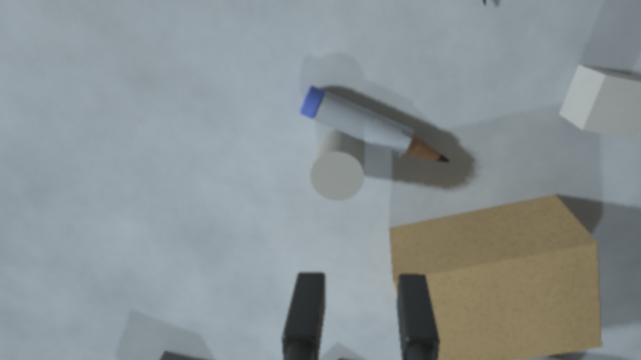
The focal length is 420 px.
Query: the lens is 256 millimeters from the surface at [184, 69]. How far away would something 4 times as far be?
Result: 1024 millimeters
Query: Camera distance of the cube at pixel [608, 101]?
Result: roughly 204 millimeters
